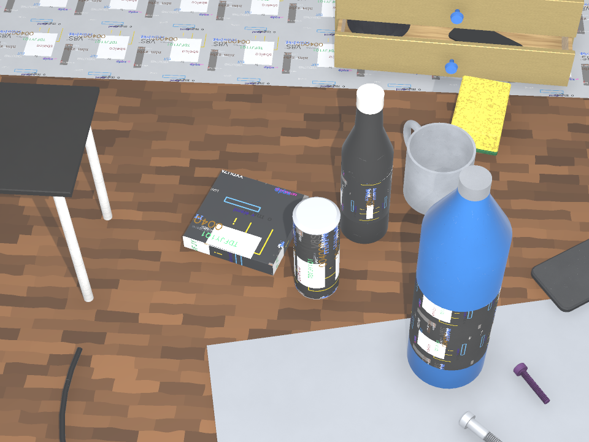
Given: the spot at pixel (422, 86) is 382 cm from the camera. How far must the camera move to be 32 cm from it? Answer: That comes to 350 cm.
